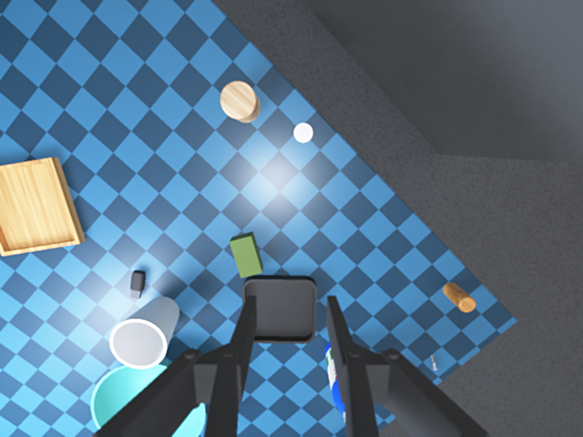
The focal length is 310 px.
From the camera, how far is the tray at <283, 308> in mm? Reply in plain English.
Its depth is about 447 millimeters.
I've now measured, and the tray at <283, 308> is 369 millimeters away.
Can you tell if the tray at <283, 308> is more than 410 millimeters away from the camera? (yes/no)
no
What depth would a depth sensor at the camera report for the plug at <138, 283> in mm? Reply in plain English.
The camera is 352 millimeters from the plug at <138, 283>.
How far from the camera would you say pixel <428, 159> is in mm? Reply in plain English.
That's 967 millimeters.
